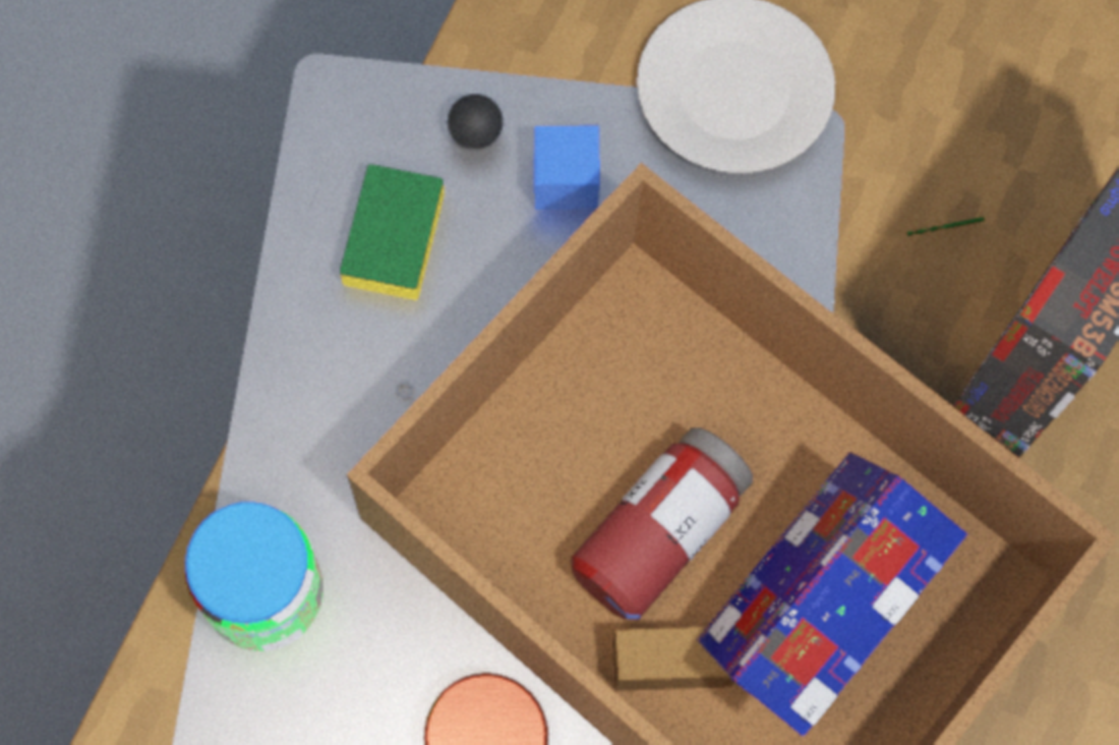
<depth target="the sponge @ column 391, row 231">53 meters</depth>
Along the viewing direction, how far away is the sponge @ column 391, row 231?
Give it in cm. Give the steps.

53 meters can't be right, so I'll go by the picture.
Actual span ≈ 9.5 cm
Edge pixels: (377, 291), (407, 171)
Span in pixels = √((407 − 377)² + (291 − 171)²) = 124 px
Focal length ≈ 1940 px
Distance from the camera = focal length × actual span ÷ span in pixels = 1940 × 9.5 ÷ 124 = 148.6 cm
